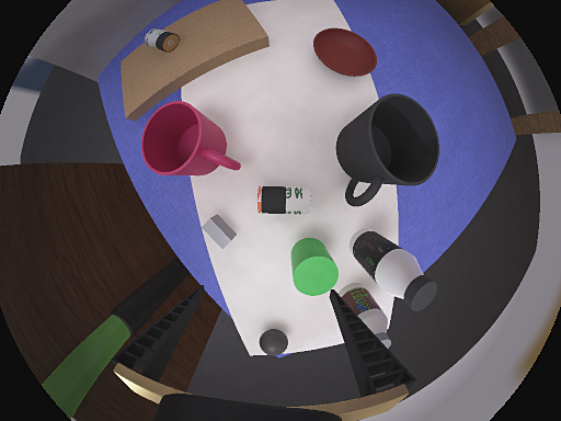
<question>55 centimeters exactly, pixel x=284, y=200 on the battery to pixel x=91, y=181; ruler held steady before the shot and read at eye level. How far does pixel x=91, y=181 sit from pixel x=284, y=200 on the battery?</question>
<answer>55 centimeters</answer>
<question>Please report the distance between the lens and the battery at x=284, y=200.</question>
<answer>16.4 centimeters</answer>
